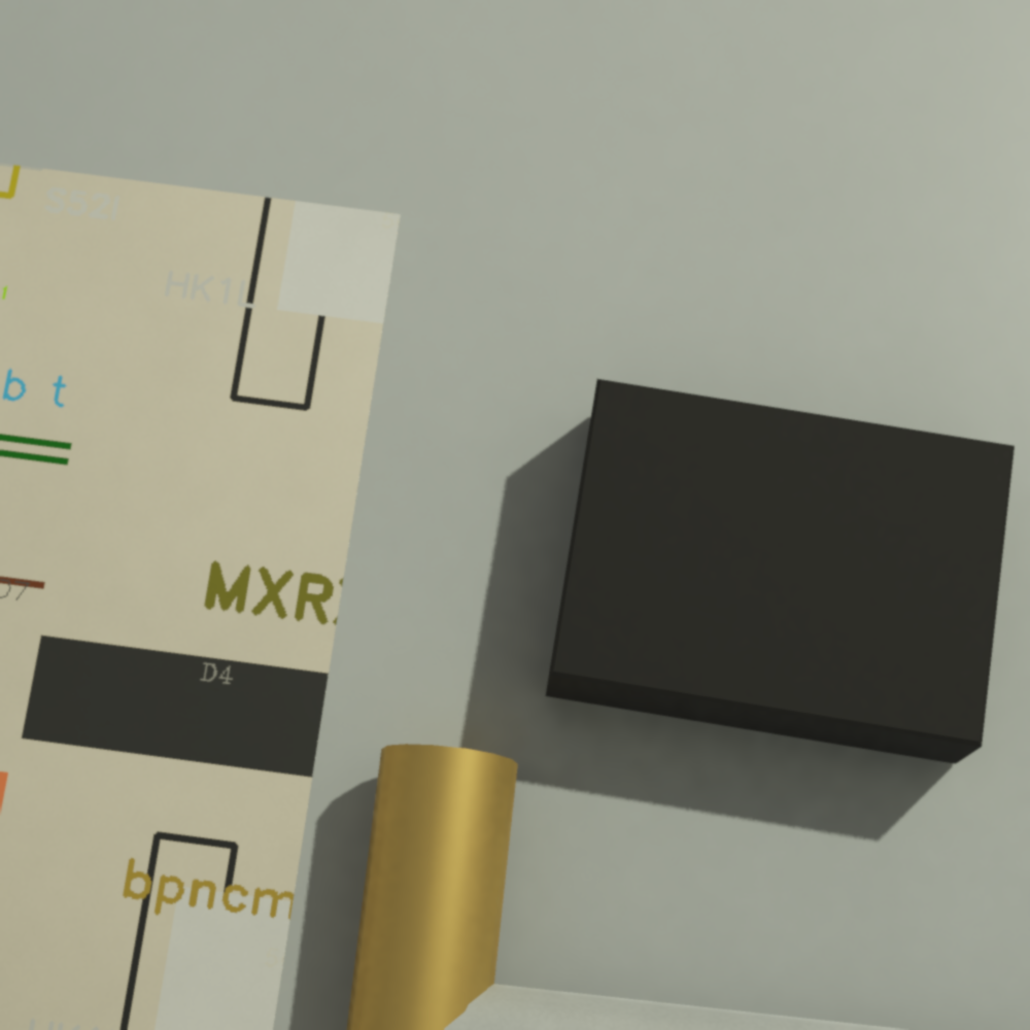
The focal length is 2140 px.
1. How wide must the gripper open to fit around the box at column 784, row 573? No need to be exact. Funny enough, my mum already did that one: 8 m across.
That 8 m doesn't fit this picture. I'd estimate 8 cm.
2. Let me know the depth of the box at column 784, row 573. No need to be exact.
Somewhere near 42 cm.
